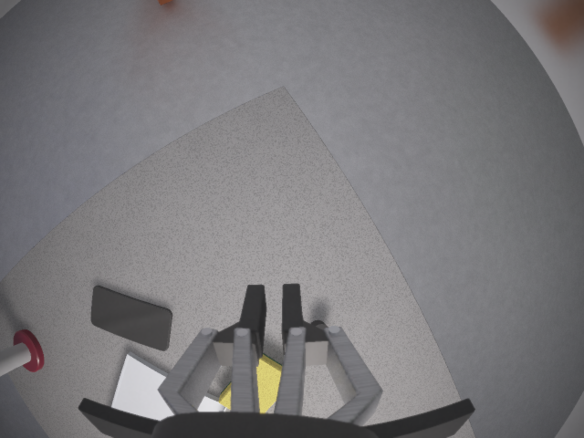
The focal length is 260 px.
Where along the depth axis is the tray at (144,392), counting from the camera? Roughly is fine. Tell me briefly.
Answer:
The camera depth at the tray at (144,392) is 32 centimeters.
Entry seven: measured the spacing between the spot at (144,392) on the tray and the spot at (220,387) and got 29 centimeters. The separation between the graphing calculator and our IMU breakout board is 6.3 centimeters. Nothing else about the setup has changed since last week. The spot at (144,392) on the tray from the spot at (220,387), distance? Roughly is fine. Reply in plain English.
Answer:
Straight-line distance, the spot at (144,392) on the tray to the spot at (220,387): 29 centimeters.
